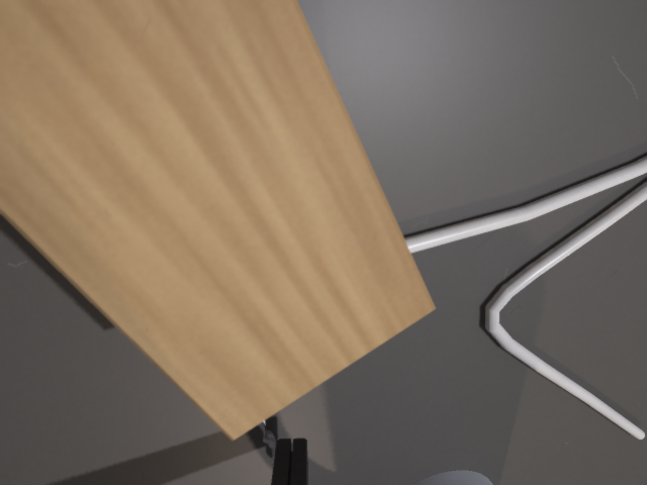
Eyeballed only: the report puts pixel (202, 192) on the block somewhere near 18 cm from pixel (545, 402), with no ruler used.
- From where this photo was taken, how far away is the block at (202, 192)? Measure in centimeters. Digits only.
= 5.6
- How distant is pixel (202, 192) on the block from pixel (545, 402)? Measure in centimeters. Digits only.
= 17.6
